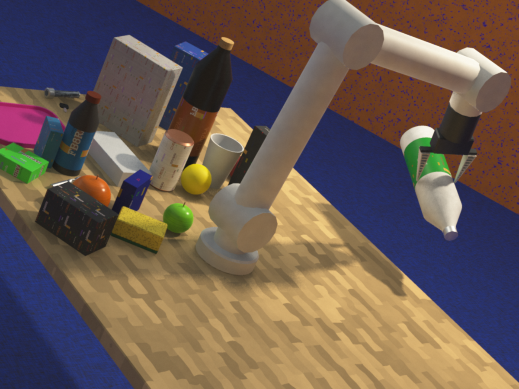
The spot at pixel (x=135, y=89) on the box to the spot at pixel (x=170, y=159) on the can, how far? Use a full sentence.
The direct distance between the spot at pixel (x=135, y=89) on the box and the spot at pixel (x=170, y=159) on the can works out to 0.8 ft.

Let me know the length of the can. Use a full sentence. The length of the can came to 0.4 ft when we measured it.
The longest visible dimension of the can is 0.4 ft.

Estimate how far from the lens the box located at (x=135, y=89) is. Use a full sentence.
The z-distance from the camera to the box located at (x=135, y=89) is 7.8 ft.

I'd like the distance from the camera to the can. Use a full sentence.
Seen from the camera, the can lies at a depth of 7.4 ft.

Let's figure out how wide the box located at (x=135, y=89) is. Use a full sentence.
The box located at (x=135, y=89) measures 0.5 ft across.

